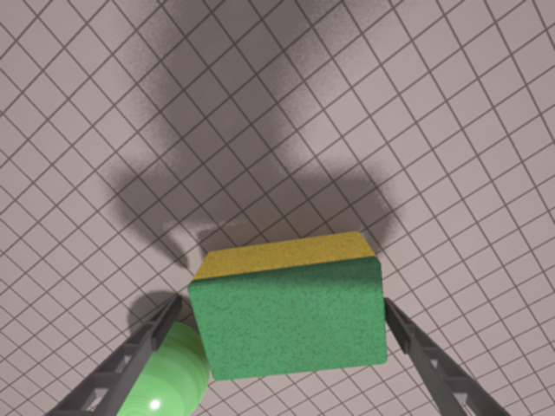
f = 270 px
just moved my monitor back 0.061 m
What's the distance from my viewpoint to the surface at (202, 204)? Around 0.163 m
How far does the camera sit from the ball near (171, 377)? Around 0.141 m
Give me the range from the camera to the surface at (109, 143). Around 0.154 m
